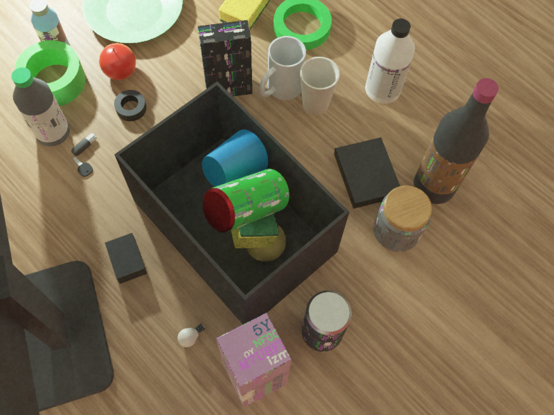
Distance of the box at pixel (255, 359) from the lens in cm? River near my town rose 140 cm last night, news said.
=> 85 cm from the camera.
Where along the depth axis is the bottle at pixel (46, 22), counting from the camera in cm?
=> Roughly 120.1 cm.
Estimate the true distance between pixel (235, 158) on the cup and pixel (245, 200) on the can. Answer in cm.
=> About 10.5 cm apart.
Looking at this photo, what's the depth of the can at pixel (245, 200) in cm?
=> 93.4 cm.
